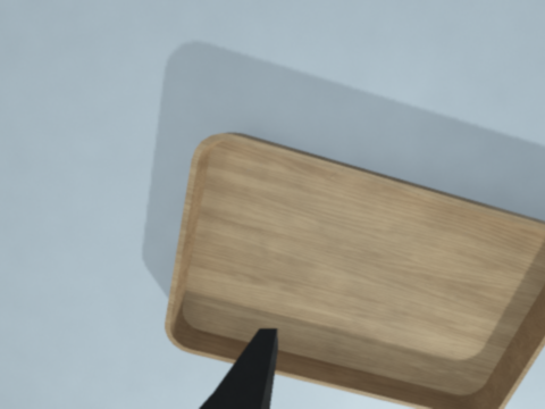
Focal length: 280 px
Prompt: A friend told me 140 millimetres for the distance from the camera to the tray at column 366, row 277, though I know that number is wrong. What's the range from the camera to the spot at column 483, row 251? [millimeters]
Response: 209 millimetres

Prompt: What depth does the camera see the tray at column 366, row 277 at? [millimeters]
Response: 231 millimetres

